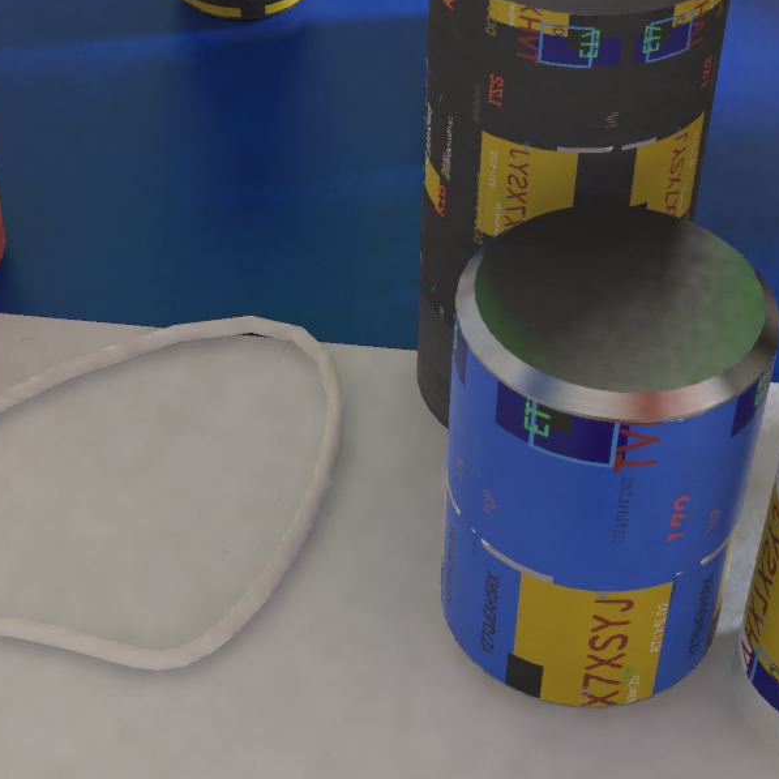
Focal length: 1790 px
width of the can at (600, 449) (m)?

roughly 0.071 meters

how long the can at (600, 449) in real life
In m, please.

0.126 meters, roughly.

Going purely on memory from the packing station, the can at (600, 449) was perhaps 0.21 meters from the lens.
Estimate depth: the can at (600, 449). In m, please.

Around 0.389 meters.

